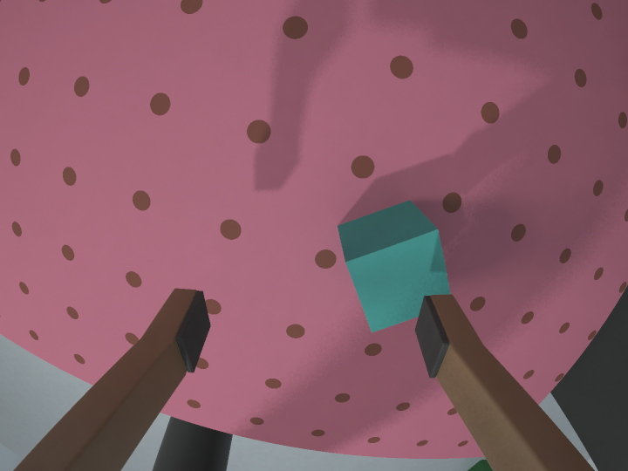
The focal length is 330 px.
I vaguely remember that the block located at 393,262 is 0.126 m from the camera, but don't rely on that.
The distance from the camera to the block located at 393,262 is 0.13 m.
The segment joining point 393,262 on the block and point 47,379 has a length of 2.396 m.
